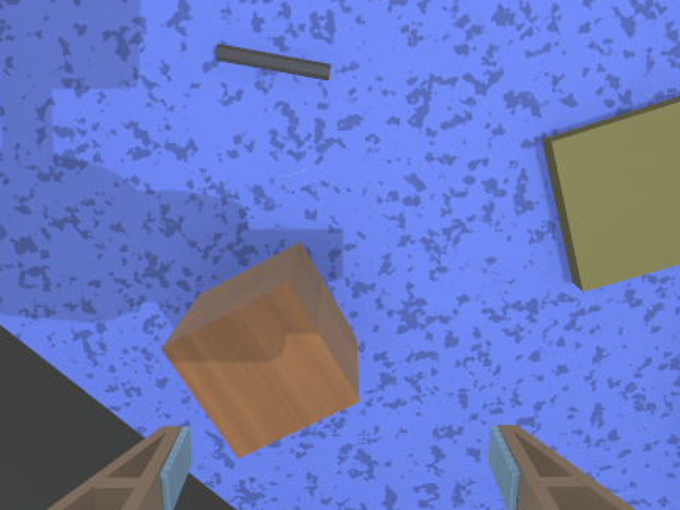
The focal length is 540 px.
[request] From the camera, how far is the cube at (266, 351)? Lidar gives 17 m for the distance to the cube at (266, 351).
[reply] That 17 m doesn't fit this picture. I'd estimate 17 centimetres.
